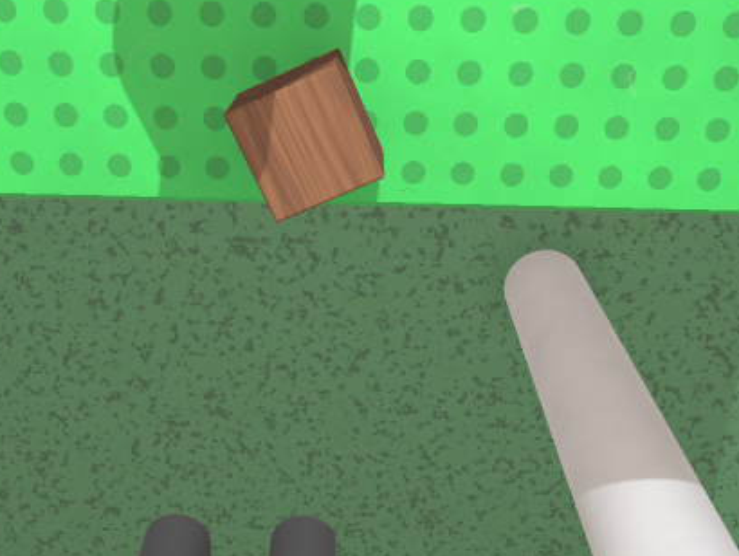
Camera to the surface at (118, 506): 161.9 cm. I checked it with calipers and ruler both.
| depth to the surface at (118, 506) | 161.9 cm. |
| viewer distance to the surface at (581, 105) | 42.3 cm. |
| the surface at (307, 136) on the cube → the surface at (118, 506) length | 137.3 cm. |
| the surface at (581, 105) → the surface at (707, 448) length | 129 cm. |
